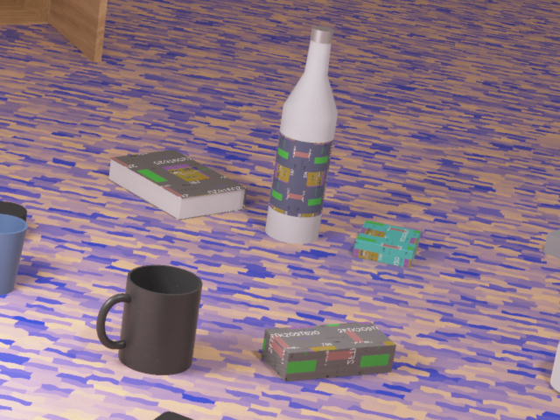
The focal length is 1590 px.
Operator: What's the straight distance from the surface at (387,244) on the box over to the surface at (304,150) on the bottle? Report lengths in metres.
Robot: Straight line: 0.2 metres.
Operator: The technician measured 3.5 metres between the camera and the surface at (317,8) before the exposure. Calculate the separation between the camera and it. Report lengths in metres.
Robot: Depth: 3.5 metres.
